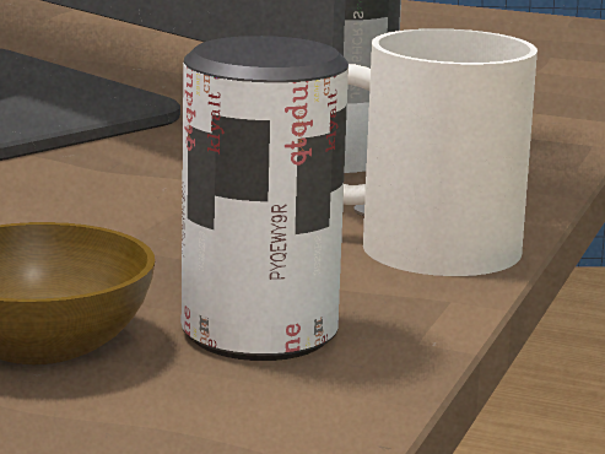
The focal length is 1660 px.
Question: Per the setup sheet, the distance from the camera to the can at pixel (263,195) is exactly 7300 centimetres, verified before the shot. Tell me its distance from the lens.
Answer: About 65 centimetres, going by the photo. Is 7300 centimetres a typo?

